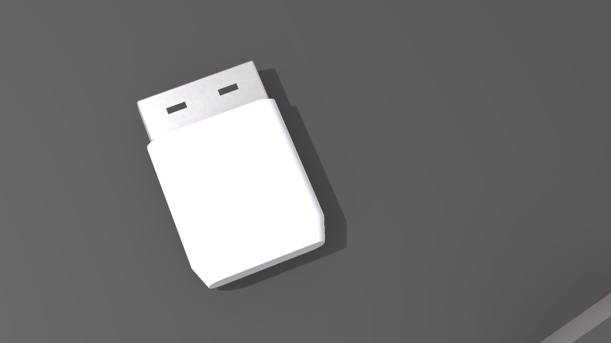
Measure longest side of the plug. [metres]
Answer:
0.051 meters
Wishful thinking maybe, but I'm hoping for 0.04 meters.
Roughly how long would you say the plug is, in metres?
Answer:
0.051 meters
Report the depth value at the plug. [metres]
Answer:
0.244 meters
